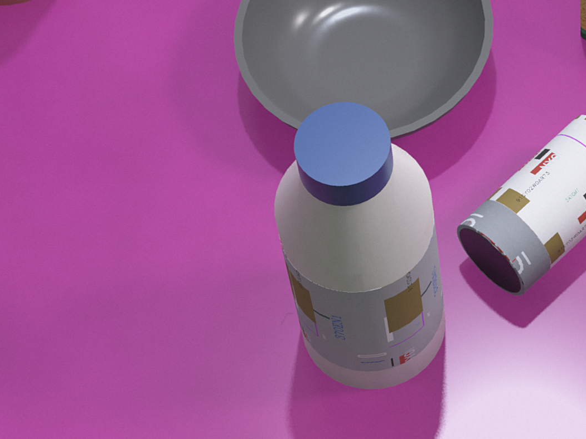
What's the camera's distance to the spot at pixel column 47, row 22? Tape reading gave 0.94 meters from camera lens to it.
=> 0.94 meters
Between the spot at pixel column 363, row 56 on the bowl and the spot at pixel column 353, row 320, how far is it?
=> 0.144 meters
